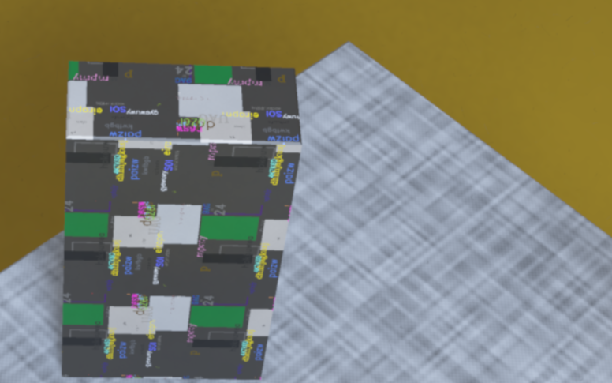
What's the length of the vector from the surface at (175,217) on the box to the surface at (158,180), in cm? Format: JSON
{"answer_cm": 2.4}
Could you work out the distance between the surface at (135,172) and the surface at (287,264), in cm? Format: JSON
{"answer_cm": 17.3}
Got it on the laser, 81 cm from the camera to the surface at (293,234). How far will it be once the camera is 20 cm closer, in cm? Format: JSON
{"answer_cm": 61}
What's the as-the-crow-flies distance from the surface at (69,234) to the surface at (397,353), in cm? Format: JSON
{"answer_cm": 18.2}
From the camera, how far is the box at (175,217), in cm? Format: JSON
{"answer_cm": 66.1}
